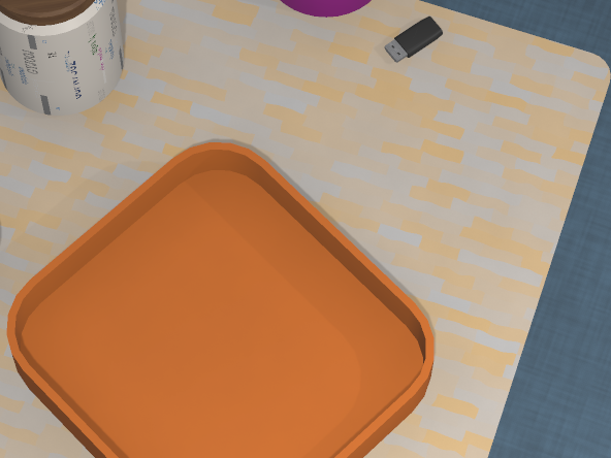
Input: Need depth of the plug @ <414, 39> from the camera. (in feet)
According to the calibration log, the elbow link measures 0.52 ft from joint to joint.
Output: 5
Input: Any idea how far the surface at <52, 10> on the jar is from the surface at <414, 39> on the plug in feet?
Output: 1
